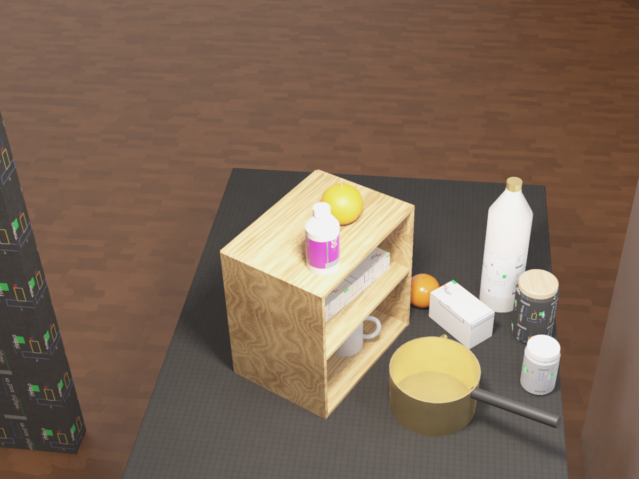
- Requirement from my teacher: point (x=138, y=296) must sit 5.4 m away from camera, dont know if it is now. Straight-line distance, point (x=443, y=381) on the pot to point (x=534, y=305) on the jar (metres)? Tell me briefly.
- About 0.24 m apart.
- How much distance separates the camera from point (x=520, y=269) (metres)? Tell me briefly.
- Somewhere near 1.99 m.
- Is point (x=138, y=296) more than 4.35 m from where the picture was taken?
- no
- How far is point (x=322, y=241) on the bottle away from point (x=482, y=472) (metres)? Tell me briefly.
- Around 0.51 m, point to point.
